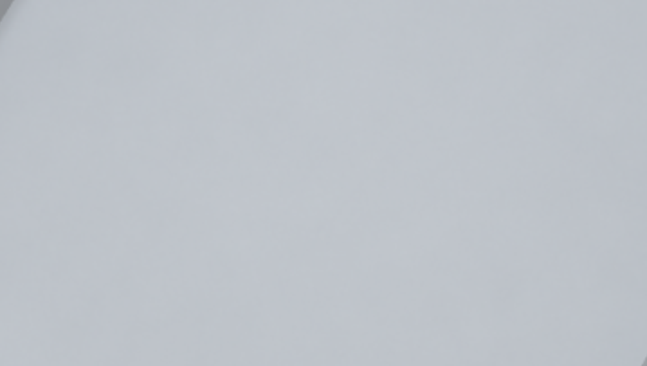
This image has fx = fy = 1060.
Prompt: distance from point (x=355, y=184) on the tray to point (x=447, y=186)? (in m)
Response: 0.025 m

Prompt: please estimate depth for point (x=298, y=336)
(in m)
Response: 0.291 m

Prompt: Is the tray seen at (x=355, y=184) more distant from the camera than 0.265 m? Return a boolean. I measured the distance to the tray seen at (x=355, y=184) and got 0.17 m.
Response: False

